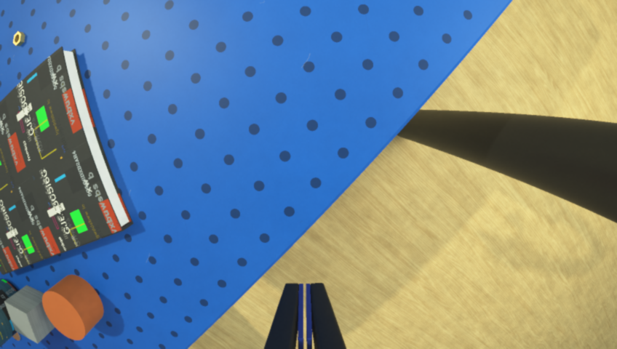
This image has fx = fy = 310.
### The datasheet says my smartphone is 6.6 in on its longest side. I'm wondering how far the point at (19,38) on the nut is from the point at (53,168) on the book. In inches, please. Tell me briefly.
Approximately 4.3 in.

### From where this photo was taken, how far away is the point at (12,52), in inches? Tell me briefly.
Somewhere near 6 in.

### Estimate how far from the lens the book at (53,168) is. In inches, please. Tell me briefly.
Around 6.2 in.

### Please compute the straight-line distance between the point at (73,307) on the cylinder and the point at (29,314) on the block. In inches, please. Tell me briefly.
Estimated: 2.6 in.

